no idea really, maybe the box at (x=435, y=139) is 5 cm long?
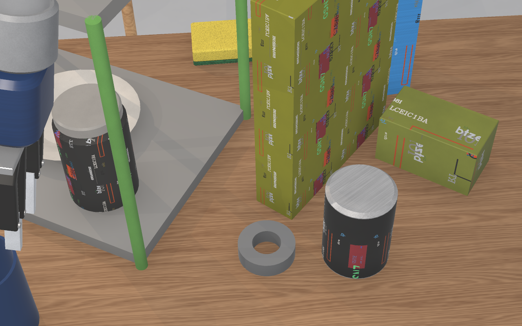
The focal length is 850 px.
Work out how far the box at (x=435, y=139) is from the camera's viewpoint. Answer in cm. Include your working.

Real span ≈ 14.3 cm
Opposite edges: (379, 119), (488, 160)
Apparent span = √((488 - 379)² + (160 - 119)²) = 116 px
Distance = focal length · real span / apparent span = 850 · 14.3 / 116 = 104.8 cm
